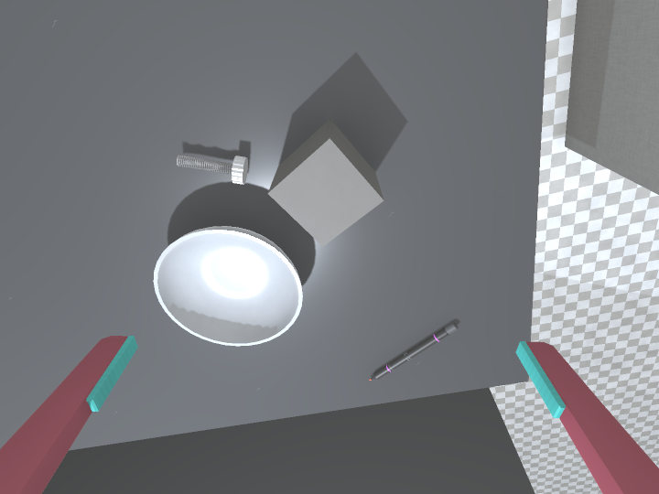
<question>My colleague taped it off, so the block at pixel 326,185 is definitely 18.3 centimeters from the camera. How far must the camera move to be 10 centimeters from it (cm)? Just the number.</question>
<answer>8.3</answer>
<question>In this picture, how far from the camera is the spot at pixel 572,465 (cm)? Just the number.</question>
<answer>137.3</answer>
